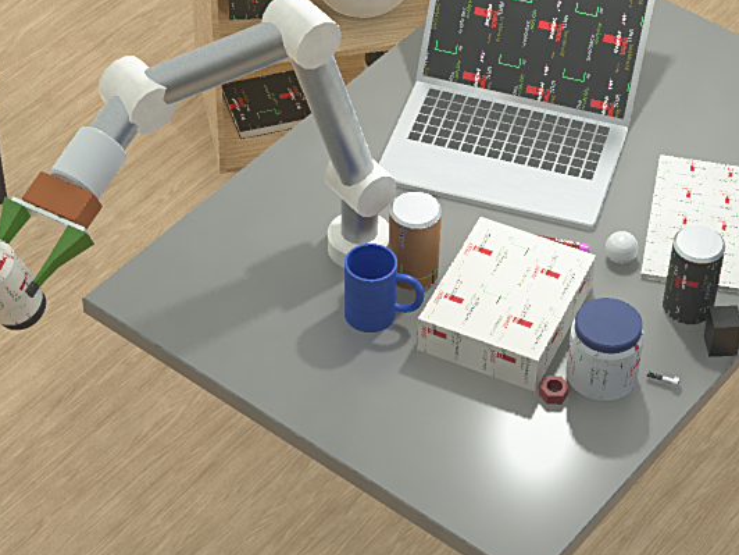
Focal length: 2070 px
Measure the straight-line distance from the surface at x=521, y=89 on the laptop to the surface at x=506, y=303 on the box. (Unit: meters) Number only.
0.44

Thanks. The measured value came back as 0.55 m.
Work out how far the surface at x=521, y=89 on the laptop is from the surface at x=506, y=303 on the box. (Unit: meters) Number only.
0.55

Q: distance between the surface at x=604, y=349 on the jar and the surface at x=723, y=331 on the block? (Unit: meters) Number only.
0.23

